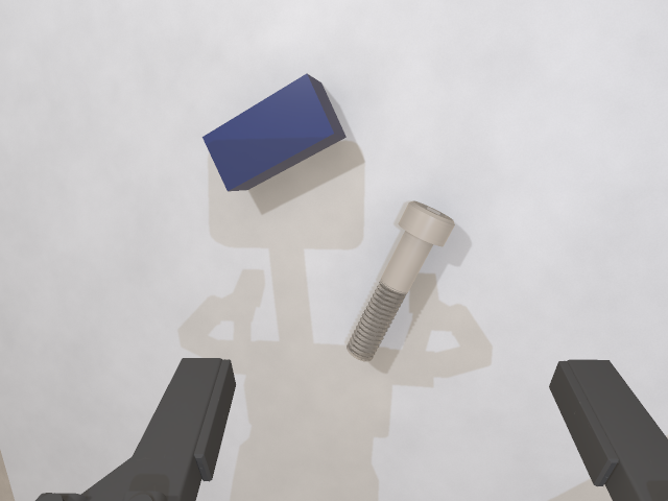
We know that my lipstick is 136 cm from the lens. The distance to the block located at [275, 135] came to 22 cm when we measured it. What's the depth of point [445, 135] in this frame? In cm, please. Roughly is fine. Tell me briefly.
Point [445, 135] is at a depth of 22 cm.
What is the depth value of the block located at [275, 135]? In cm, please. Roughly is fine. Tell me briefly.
The z-distance from the camera to the block located at [275, 135] is 22 cm.
